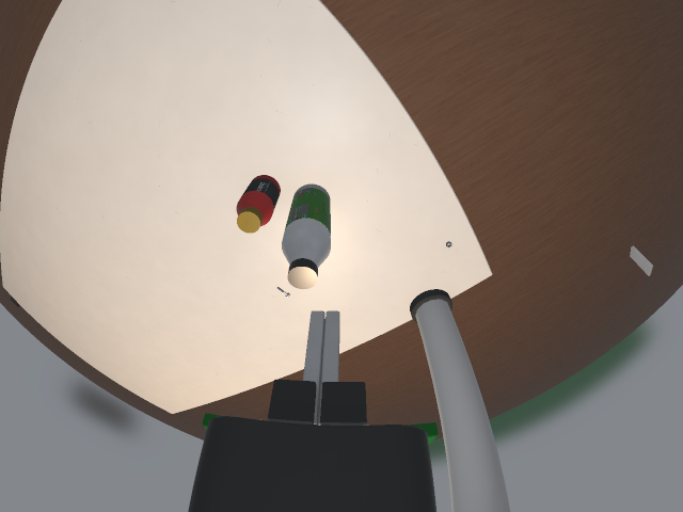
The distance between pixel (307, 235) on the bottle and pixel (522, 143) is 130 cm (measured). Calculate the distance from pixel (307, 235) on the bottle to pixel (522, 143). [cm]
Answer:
130
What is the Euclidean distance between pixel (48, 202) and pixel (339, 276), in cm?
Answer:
67
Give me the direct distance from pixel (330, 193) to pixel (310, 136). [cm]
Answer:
9
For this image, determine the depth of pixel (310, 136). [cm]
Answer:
36
